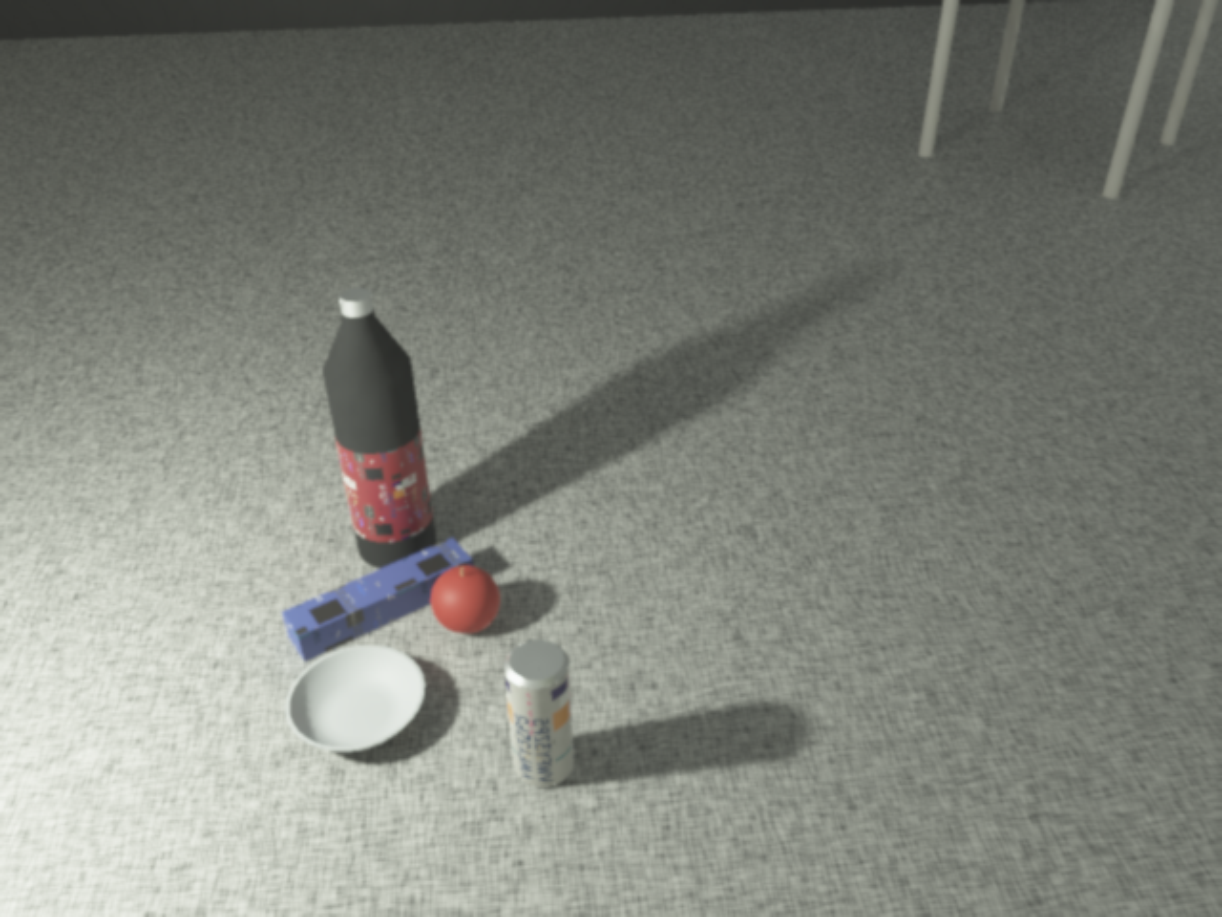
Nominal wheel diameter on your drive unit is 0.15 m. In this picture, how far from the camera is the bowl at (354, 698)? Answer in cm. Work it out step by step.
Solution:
Real span ≈ 12.2 cm
Edge pixels: (287, 698), (421, 698)
Span in the image = 421 - 287 = 134 px
Focal length ≈ 1040 px
Distance = focal length * real span / span in the image = 1040 * 12.2 / 134 = 94.7 cm
